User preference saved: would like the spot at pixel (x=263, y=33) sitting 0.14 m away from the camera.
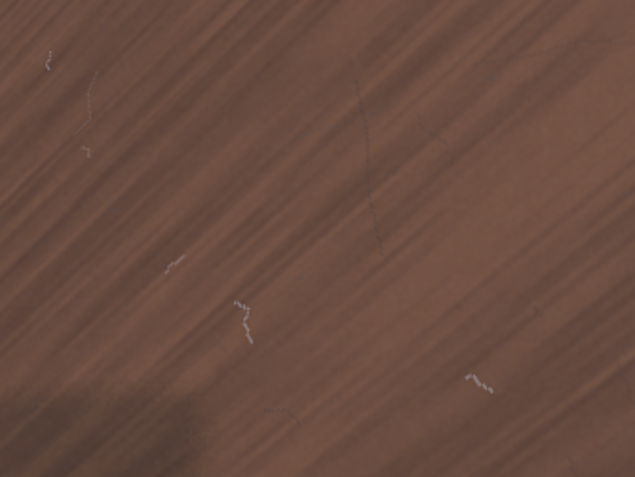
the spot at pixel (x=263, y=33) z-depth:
0.249 m
